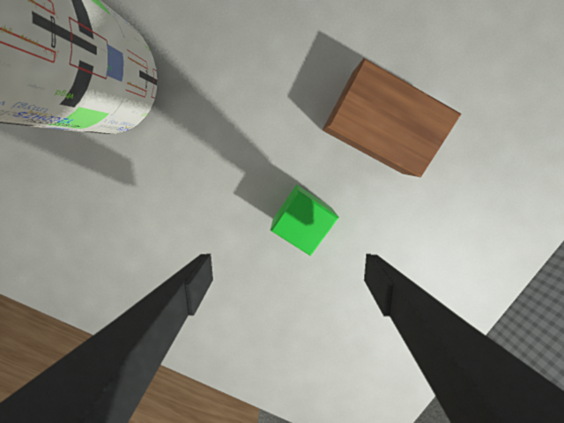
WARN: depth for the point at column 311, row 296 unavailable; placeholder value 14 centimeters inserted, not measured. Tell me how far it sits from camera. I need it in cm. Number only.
18.3

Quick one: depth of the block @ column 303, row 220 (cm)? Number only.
14.1

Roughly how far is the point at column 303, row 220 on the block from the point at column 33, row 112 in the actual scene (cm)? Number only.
12.1

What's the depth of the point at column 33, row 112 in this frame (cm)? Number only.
9.6

